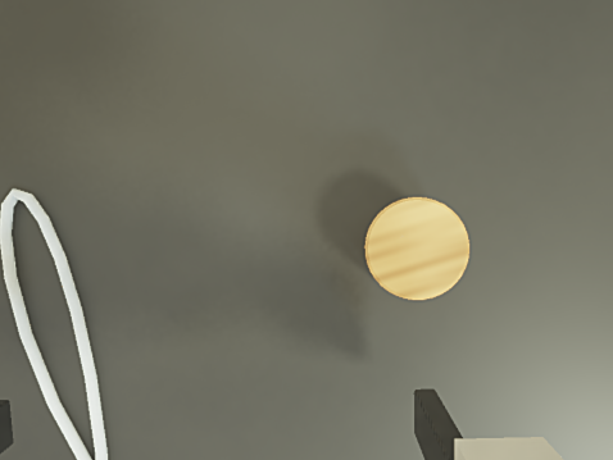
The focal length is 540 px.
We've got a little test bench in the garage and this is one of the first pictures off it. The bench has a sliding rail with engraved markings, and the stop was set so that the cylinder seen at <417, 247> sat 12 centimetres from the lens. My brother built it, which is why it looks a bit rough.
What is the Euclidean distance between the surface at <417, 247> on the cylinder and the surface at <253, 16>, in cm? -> 8.8
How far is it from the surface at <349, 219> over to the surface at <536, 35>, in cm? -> 7.2
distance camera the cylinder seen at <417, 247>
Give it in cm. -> 12
